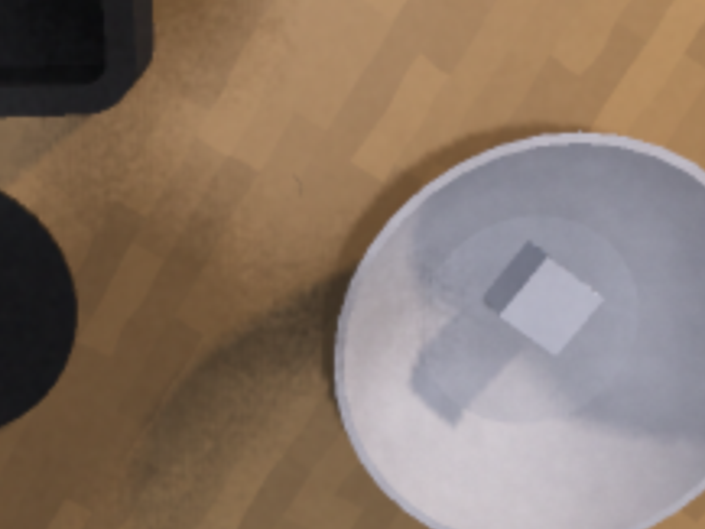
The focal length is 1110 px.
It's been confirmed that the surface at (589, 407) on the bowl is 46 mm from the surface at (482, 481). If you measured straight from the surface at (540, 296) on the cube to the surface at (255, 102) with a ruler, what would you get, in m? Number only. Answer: 0.109
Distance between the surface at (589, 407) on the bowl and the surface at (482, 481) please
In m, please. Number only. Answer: 0.046
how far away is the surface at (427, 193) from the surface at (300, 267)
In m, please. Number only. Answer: 0.061
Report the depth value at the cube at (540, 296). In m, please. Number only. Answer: 0.352
